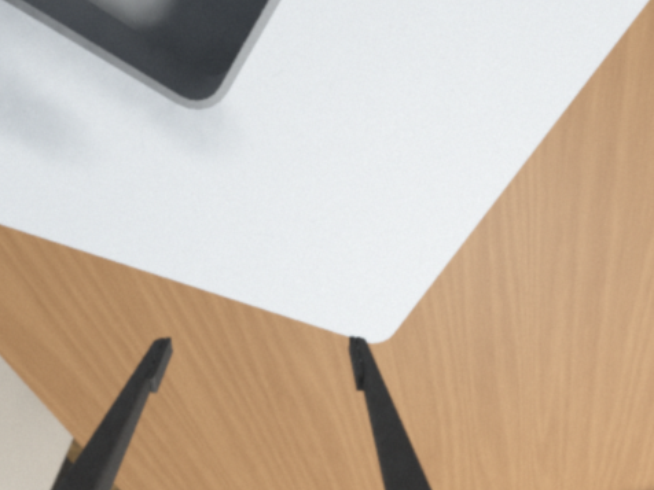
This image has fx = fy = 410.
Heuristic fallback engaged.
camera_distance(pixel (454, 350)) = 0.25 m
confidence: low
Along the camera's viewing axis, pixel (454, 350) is 0.306 m out.
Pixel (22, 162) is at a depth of 0.196 m.
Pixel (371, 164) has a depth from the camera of 0.221 m.
